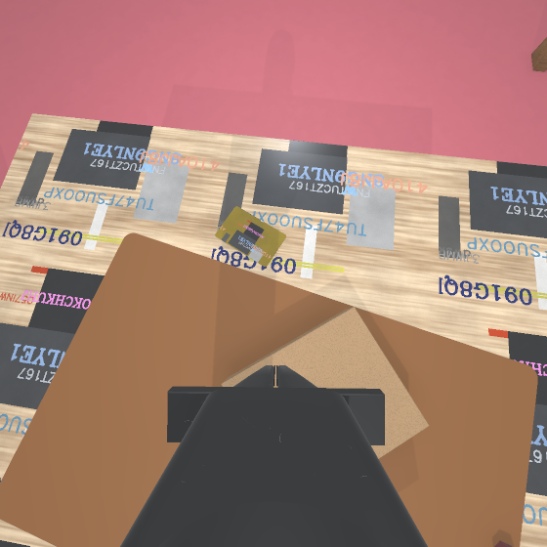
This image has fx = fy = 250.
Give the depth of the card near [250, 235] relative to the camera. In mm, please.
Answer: 341
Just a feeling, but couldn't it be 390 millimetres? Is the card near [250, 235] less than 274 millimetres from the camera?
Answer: No
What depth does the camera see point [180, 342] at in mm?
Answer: 311
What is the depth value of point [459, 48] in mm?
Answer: 1354
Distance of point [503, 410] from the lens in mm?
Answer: 286
